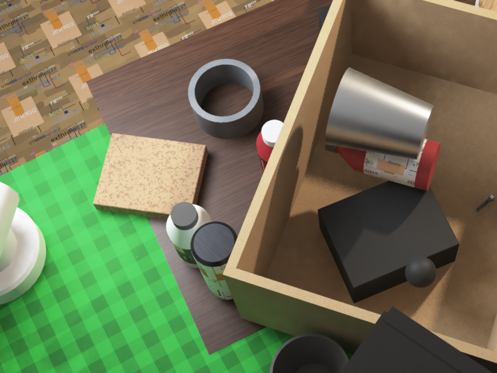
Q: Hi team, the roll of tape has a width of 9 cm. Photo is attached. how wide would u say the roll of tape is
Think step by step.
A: Physical size: about 9.0 cm (your figure)
So the width is 9.0 cm.
